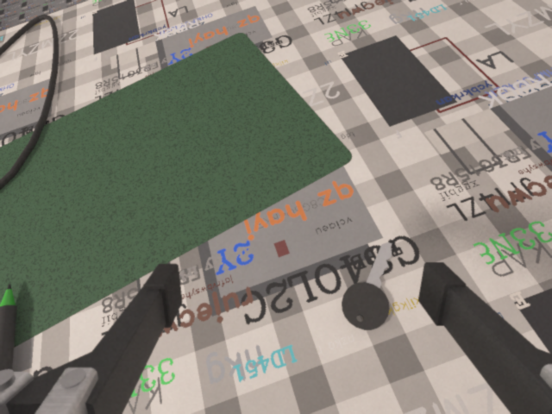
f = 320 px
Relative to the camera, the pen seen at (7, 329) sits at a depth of 21.3 cm.
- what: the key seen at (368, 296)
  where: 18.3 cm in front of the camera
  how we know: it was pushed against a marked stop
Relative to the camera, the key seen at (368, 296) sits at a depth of 18.3 cm.
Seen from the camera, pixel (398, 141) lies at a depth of 23.5 cm.
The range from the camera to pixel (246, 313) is 19.2 cm.
